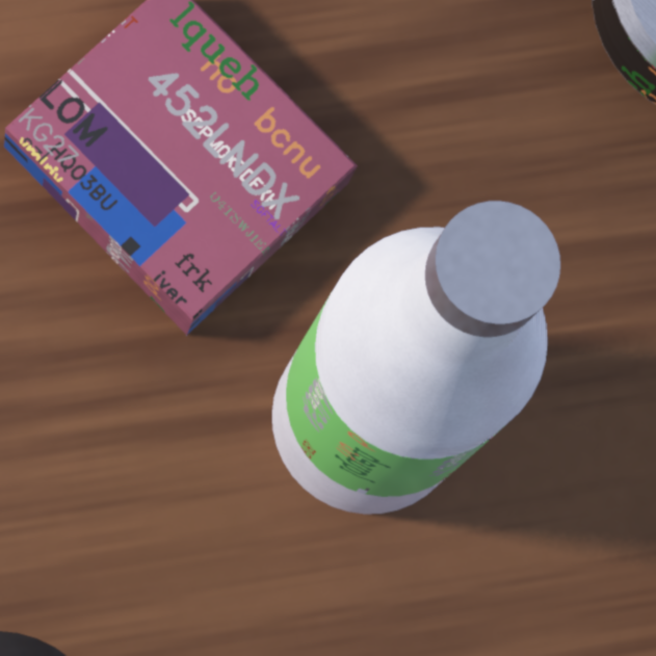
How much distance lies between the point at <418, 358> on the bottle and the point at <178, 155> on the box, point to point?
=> approximately 182 mm
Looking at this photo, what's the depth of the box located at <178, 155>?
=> approximately 928 mm
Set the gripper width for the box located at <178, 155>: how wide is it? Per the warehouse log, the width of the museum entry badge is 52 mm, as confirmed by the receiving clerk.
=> approximately 85 mm
